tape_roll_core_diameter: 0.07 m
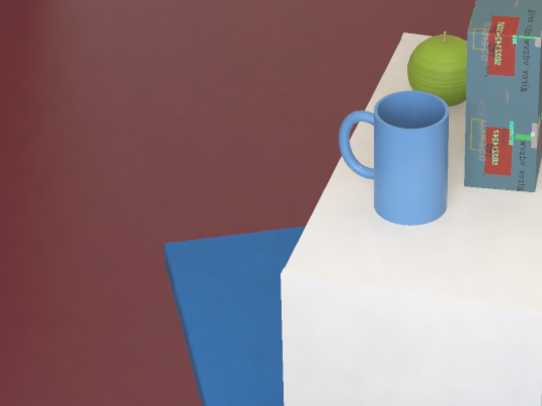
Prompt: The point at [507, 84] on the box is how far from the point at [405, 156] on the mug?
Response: 0.11 m.

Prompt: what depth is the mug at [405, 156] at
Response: 2.34 m.

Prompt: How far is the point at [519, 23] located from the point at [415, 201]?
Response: 0.18 m.

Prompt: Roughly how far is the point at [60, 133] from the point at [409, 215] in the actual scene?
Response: 2.51 m.

